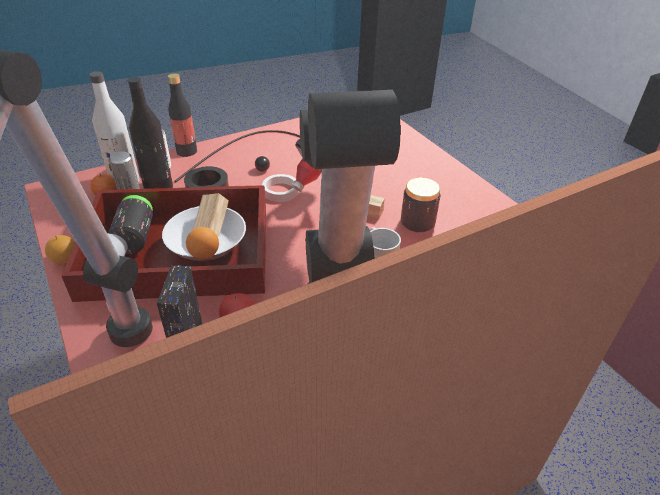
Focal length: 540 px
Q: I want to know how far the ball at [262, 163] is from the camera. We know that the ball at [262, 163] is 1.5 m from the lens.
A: 1.5 m
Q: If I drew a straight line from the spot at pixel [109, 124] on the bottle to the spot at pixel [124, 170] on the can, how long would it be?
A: Approximately 0.124 m
